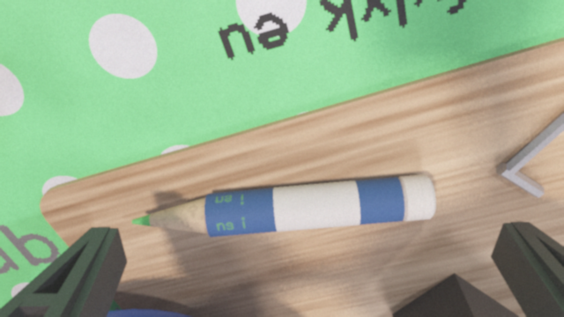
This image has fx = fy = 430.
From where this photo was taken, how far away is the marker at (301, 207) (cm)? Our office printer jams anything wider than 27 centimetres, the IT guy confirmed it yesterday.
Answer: 12.5
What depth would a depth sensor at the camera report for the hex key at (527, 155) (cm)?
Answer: 12.6
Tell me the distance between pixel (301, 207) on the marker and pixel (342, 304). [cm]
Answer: 6.5
